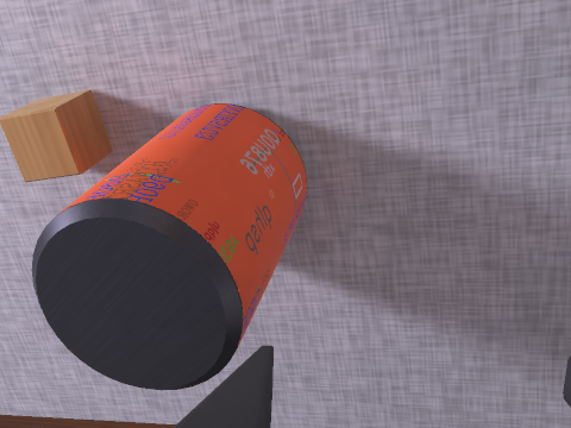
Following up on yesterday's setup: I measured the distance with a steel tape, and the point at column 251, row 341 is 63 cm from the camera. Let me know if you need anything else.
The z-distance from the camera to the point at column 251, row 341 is 63 cm.
